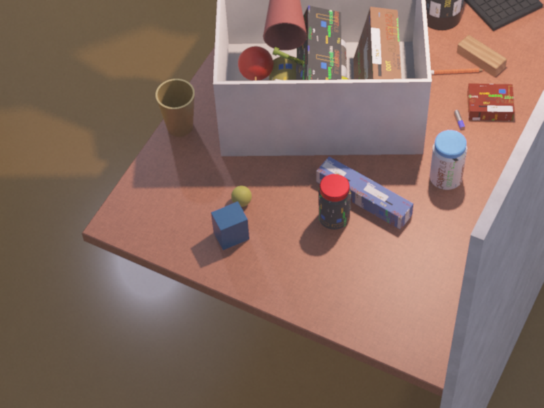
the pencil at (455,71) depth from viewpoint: 2.59 meters
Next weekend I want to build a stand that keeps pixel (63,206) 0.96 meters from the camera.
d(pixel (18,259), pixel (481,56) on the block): 1.31 meters
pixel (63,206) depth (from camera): 3.28 meters
